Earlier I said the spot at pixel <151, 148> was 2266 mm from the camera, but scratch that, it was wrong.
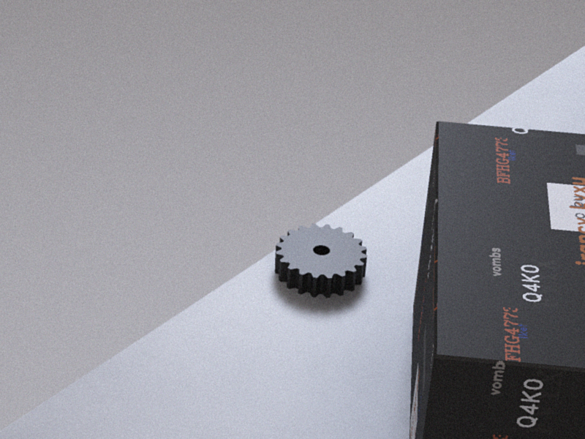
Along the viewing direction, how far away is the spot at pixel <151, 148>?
2202 mm.

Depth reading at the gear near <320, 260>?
576 mm.

